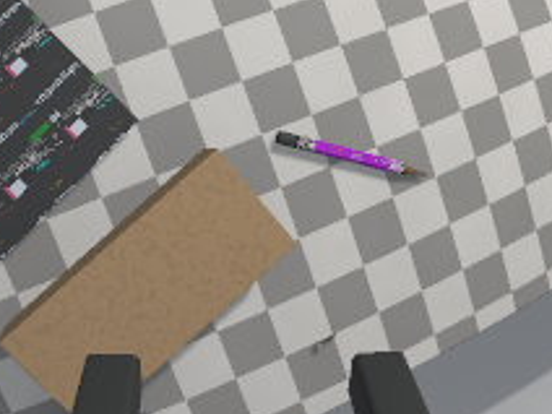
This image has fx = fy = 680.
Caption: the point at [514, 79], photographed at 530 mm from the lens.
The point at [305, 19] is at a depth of 474 mm.
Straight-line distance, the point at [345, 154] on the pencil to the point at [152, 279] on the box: 164 mm.
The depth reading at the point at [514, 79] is 530 mm.
